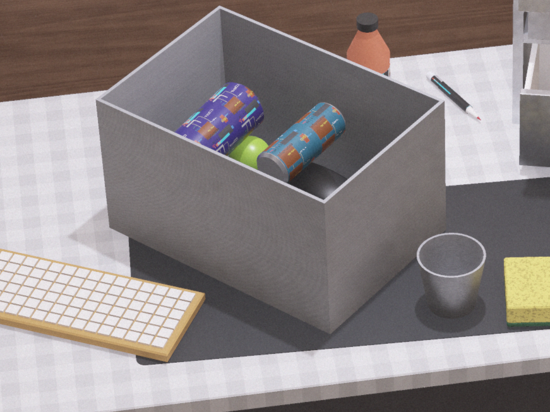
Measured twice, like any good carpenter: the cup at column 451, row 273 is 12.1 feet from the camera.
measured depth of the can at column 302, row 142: 12.1 feet.
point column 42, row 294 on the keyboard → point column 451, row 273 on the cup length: 1.8 feet.
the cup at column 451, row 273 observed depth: 12.1 feet.
